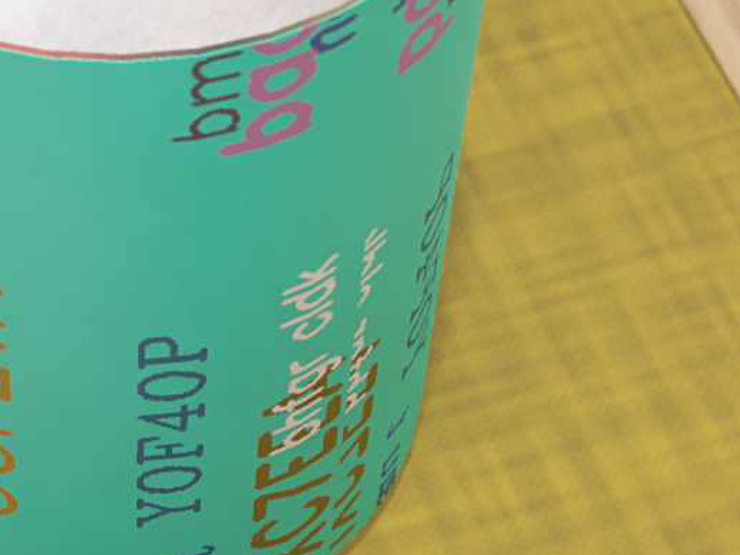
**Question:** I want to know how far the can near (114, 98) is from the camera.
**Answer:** About 23.9 cm.

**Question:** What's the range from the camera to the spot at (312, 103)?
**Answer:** About 24.8 cm.

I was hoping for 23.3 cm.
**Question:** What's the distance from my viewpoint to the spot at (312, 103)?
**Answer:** About 24.8 cm.

